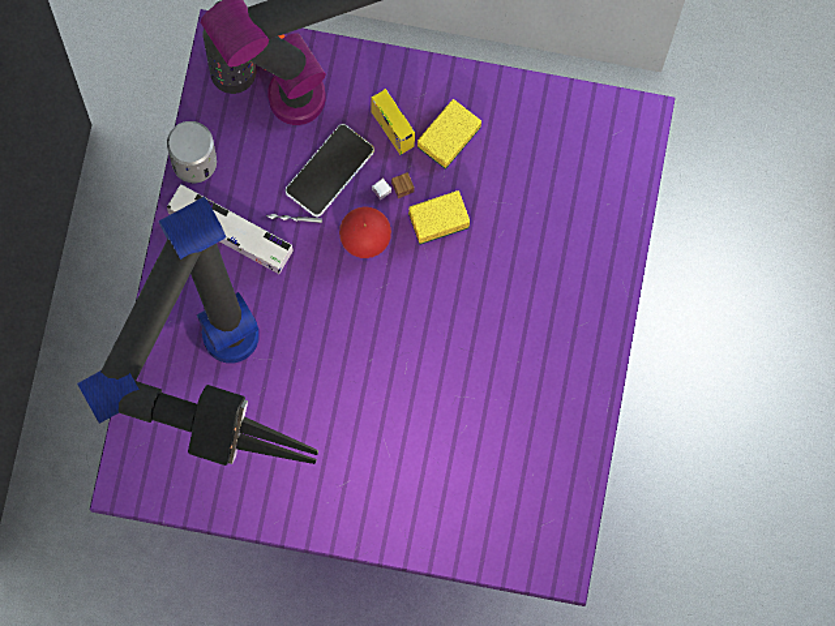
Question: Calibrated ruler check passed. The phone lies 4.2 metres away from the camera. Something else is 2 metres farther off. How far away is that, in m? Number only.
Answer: 6.2

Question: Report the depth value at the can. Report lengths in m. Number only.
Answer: 4.1

